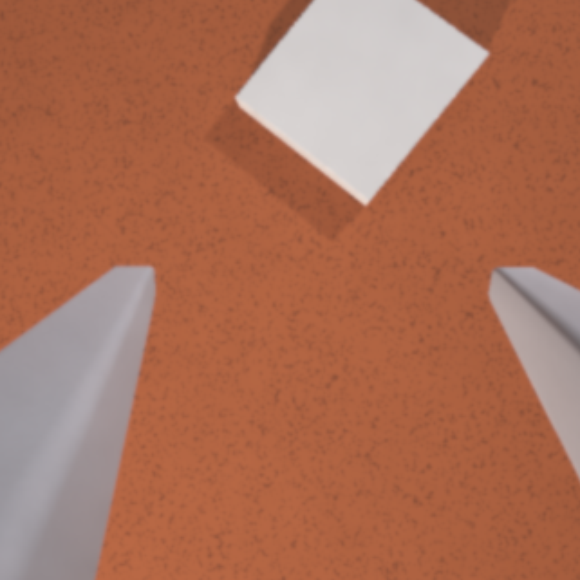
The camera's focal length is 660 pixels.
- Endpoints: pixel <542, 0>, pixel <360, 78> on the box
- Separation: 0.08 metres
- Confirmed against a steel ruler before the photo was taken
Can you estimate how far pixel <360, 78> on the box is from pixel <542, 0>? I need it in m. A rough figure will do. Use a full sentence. Pixel <360, 78> on the box and pixel <542, 0> are 0.08 metres apart.
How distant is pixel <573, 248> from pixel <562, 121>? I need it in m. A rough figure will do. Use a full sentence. Measured point to point, pixel <562, 121> and pixel <573, 248> are 0.05 metres apart.
